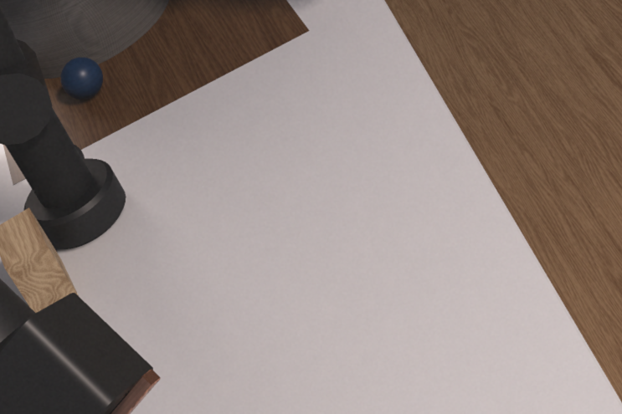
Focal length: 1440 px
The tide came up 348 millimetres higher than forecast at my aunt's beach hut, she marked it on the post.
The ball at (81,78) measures 41 millimetres across.
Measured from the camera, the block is 1170 millimetres away.
